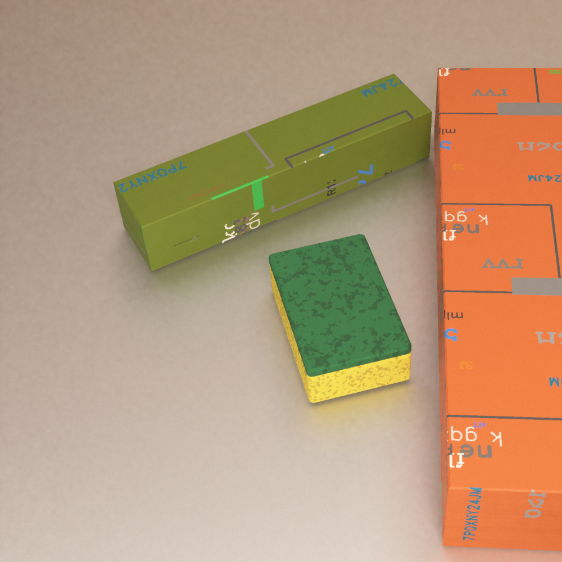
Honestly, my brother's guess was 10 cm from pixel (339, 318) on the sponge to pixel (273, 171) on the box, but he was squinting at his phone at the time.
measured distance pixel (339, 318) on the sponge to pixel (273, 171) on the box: 11 cm
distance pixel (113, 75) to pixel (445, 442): 41 cm
